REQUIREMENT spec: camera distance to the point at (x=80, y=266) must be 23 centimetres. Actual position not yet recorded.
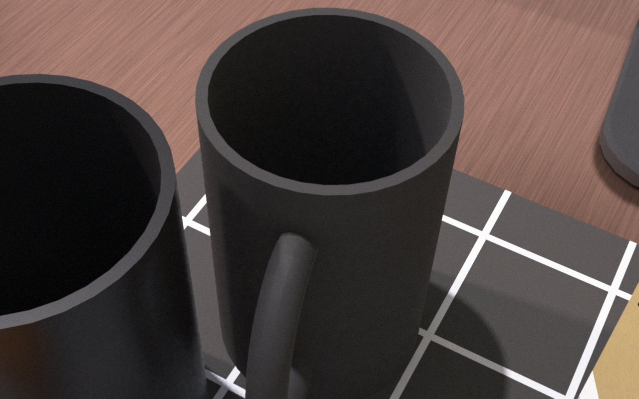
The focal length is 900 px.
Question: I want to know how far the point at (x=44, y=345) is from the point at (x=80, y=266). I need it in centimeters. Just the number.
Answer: 9.4

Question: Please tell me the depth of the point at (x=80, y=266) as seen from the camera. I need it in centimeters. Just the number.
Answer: 26.8

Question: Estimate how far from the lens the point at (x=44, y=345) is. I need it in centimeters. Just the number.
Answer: 17.7

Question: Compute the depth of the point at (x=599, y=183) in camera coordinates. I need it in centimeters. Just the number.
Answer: 34.2

